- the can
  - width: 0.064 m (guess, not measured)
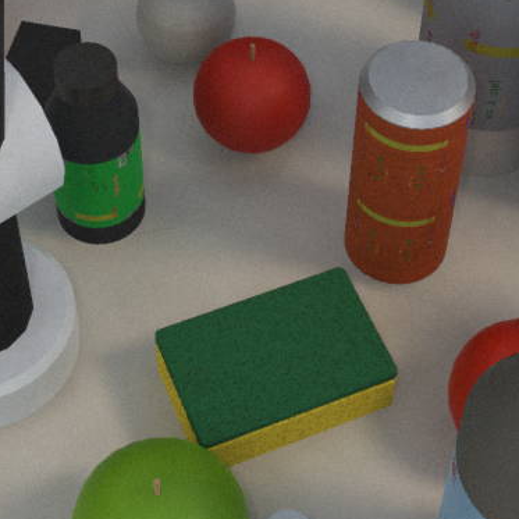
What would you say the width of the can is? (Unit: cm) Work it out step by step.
Distance from the camera ≈ 68.8 cm
Endpoints: (352, 156), (461, 168)
Apparent size = √((461 − 352)² + (168 − 156)²) = 110 px
Focal length ≈ 1470 px
Actual size = distance from the camera × apparent size / focal length = 68.8 × 110 / 1470 = 5.1 cm
